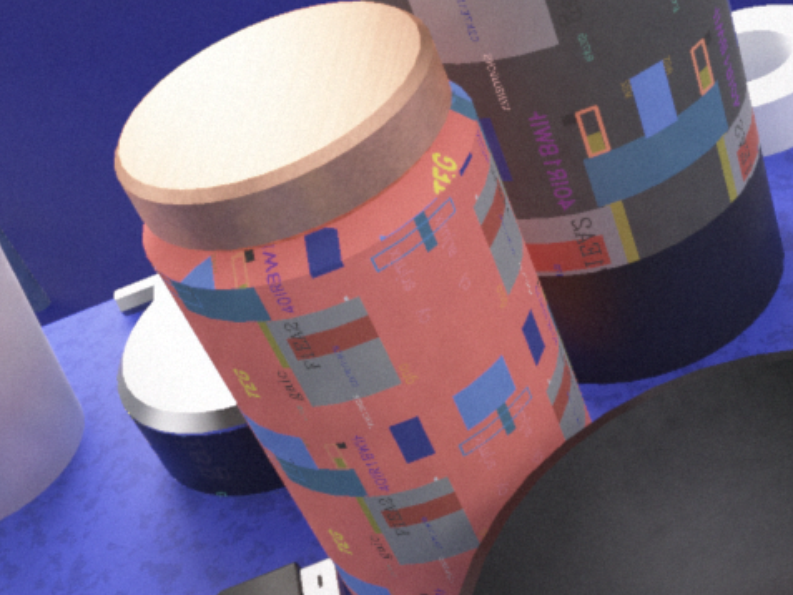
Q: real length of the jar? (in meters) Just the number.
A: 0.117
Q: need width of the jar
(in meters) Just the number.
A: 0.07
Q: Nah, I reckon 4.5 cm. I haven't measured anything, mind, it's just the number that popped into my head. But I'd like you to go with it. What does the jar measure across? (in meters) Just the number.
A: 0.07
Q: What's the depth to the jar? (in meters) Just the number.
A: 0.253
